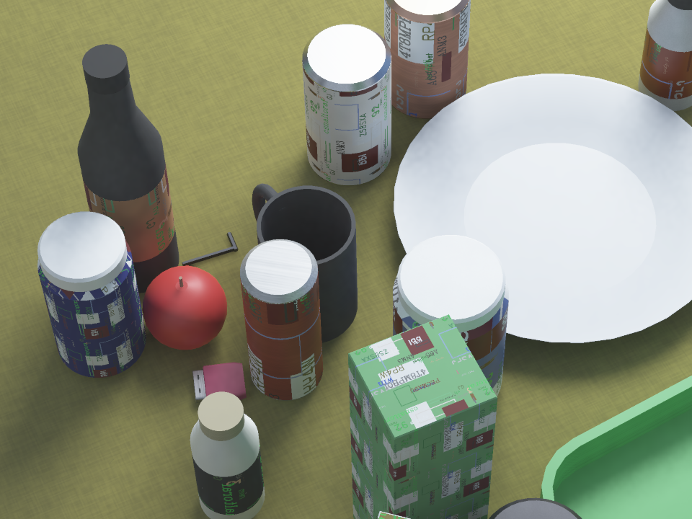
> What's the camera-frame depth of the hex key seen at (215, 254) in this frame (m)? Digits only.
1.52
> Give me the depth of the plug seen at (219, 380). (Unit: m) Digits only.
1.45
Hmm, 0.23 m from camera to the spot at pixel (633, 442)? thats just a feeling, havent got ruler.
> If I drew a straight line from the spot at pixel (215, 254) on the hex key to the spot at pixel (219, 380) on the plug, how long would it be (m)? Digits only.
0.12
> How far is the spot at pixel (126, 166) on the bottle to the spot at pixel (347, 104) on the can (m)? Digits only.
0.18
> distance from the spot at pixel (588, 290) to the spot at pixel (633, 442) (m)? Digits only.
0.13
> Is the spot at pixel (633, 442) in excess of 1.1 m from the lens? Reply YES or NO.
YES
